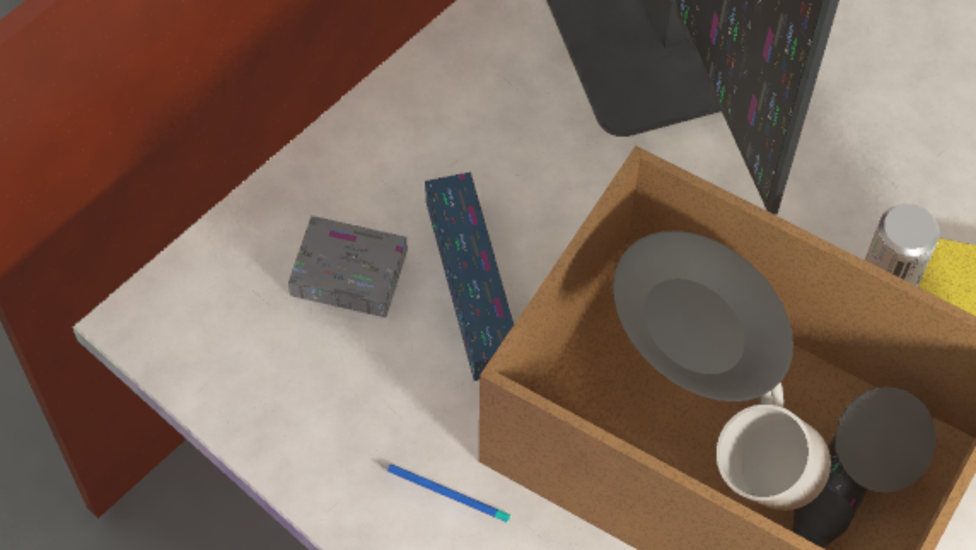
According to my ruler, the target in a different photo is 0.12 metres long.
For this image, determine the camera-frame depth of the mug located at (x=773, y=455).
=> 1.61 metres
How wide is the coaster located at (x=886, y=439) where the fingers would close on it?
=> 0.09 metres
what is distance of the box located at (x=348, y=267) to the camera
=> 1.71 metres
